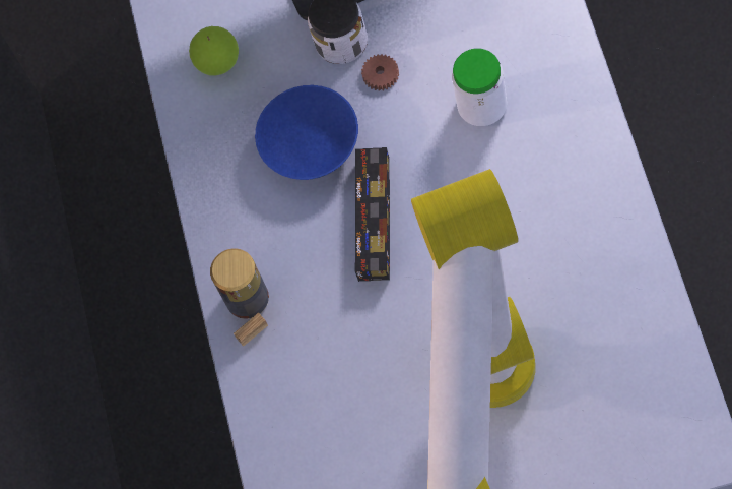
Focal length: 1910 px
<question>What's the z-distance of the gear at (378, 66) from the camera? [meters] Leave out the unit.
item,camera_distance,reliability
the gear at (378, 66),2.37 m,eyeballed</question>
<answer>2.96</answer>
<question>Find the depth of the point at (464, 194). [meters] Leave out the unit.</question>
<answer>2.21</answer>
